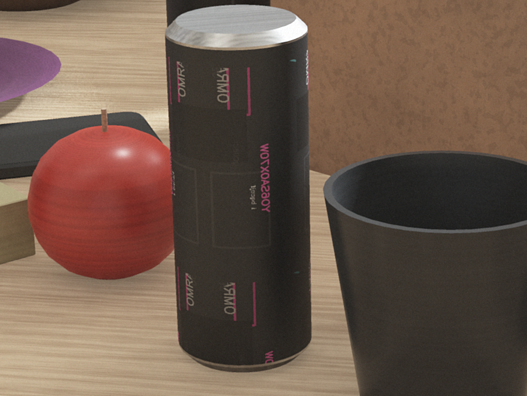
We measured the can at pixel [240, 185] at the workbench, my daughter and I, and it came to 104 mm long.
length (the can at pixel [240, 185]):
104 mm.
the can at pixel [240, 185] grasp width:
39 mm.
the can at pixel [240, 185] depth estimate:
450 mm.
